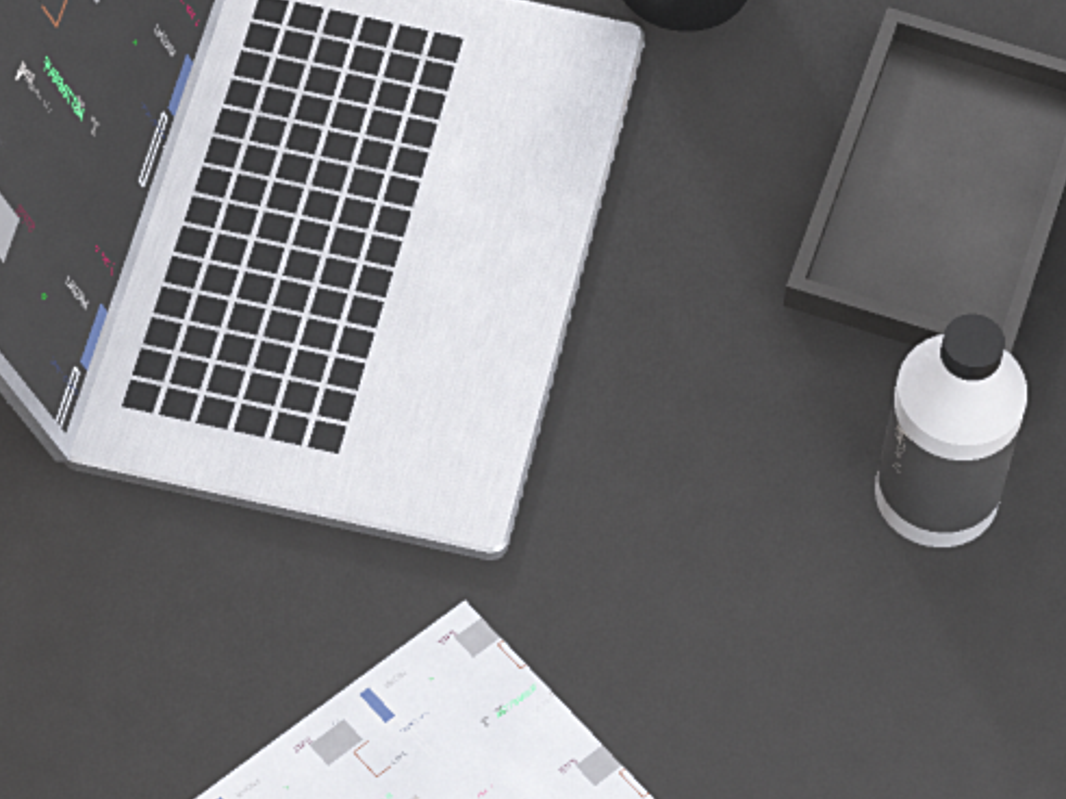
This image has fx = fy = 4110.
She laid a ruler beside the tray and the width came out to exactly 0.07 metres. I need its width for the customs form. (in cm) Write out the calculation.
Real size: about 7.0 cm, as given
There's nothing to calculate: the width is 7.0 cm.
